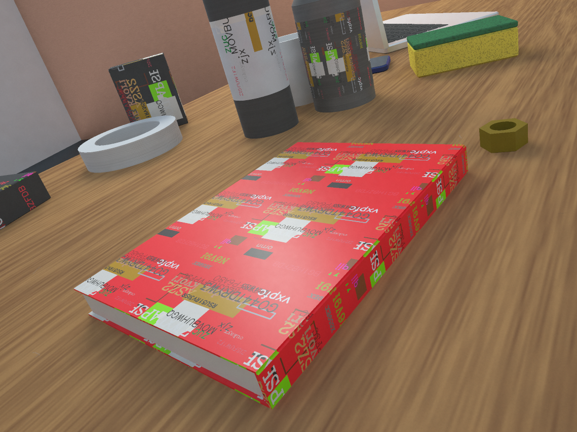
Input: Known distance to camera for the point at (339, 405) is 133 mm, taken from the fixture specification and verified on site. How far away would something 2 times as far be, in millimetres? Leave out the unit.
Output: 266
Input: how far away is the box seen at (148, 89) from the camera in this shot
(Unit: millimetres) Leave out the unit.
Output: 500
